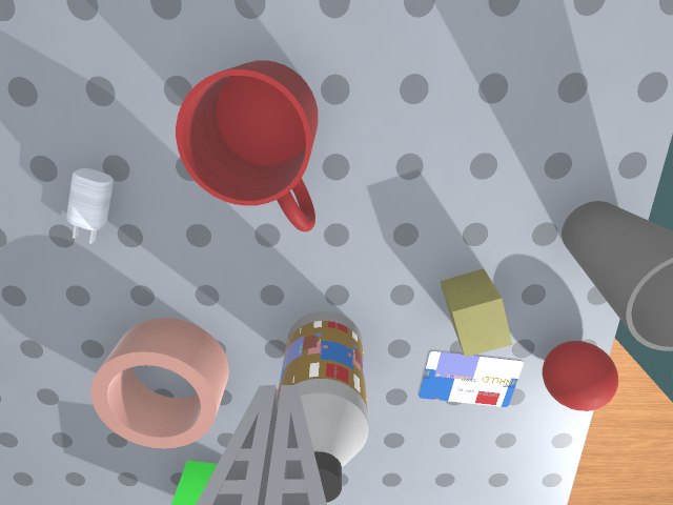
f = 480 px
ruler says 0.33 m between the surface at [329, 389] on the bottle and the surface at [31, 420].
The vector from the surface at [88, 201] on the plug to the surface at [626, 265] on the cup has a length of 0.36 m.
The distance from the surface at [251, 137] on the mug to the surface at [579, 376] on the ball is 0.31 m.
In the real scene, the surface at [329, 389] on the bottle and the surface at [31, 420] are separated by 0.33 m, point to point.
